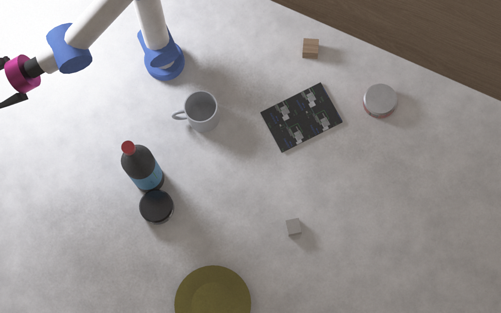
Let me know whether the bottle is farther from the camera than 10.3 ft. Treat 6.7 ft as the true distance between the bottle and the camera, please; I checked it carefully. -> No.
